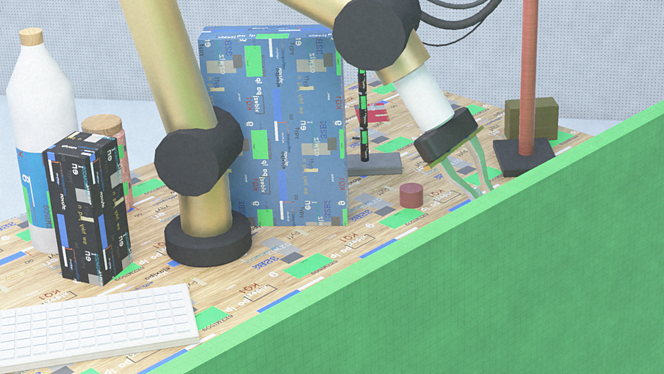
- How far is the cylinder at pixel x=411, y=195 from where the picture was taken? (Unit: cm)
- 174 centimeters
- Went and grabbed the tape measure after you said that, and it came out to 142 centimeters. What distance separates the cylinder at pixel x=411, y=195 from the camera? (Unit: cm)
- 142 centimeters
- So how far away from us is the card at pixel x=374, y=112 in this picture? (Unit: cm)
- 170 centimeters
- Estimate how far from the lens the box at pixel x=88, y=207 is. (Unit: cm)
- 125 centimeters
